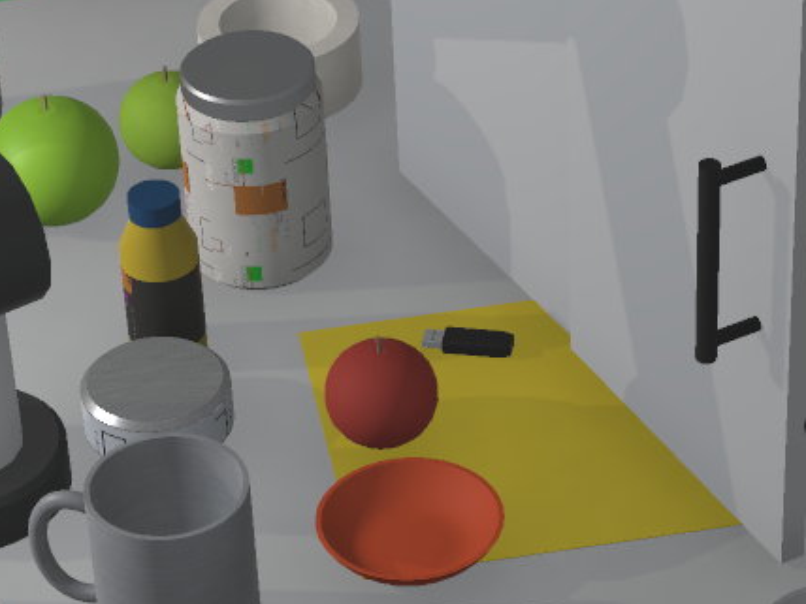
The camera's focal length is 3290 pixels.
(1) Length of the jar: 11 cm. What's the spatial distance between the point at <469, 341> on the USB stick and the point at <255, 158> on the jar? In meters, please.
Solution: 0.12 m
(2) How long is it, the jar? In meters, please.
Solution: 0.11 m
